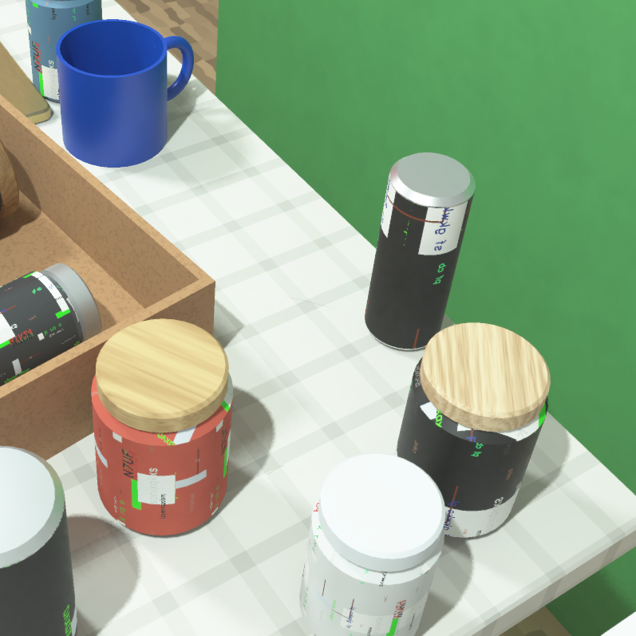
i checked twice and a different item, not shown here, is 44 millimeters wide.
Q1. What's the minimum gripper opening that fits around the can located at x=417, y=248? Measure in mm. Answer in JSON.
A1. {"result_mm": 51}

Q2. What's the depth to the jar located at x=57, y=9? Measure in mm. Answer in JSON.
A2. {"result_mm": 867}

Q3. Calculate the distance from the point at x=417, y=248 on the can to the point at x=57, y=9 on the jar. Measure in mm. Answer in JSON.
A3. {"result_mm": 378}

